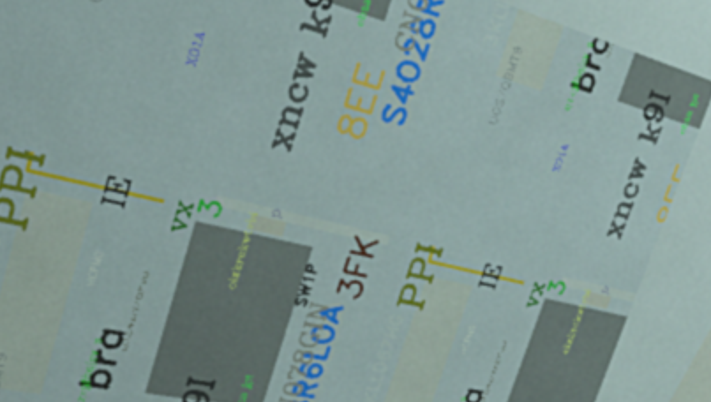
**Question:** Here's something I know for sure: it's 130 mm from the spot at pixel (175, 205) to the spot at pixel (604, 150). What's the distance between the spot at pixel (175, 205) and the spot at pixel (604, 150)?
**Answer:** 130 mm.

